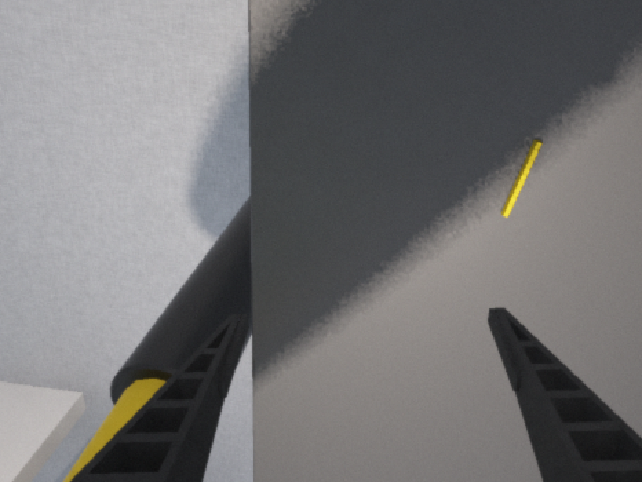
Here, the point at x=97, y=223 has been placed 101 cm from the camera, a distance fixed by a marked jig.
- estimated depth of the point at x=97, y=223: 101 cm
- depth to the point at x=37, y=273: 110.7 cm
